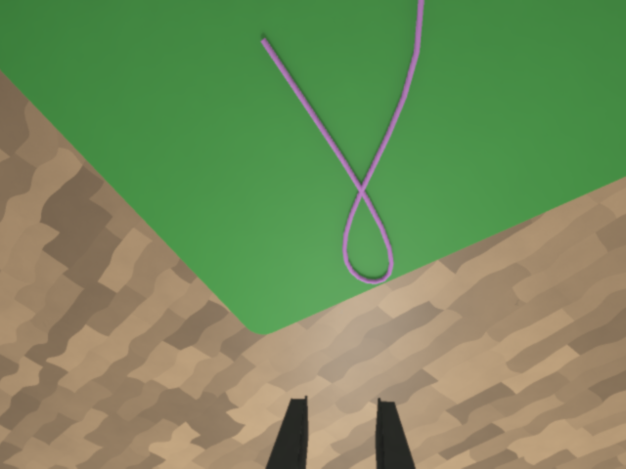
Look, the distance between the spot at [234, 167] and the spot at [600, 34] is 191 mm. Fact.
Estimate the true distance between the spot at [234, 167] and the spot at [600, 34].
191 mm

